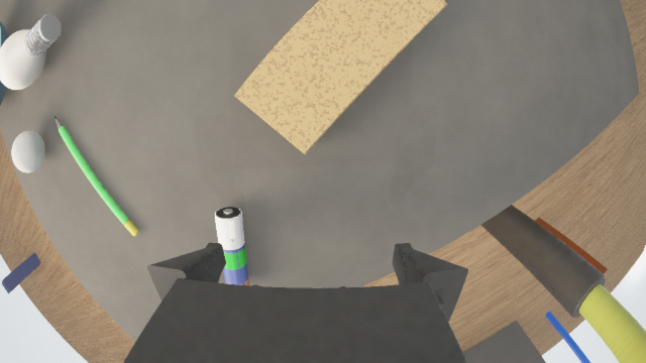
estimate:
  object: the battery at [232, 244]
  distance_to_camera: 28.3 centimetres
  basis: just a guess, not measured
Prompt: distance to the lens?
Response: Roughly 15.7 centimetres

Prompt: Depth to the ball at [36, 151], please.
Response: Roughly 12.5 centimetres

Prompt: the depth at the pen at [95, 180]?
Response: Roughly 15.1 centimetres

